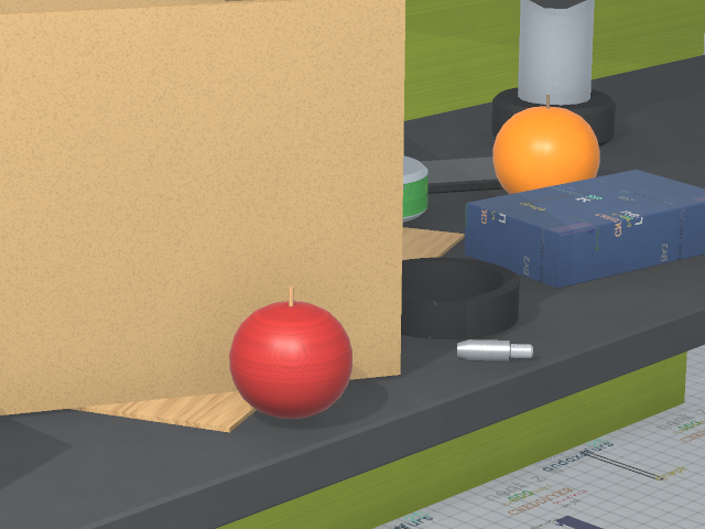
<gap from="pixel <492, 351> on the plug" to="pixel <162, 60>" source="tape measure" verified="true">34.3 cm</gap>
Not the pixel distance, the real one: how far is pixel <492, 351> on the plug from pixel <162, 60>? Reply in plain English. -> I'll go with the given 34.3 cm.
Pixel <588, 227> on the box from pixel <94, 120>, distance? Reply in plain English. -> Straight line: 50.8 cm.
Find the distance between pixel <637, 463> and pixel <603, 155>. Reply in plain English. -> I get 131 cm.
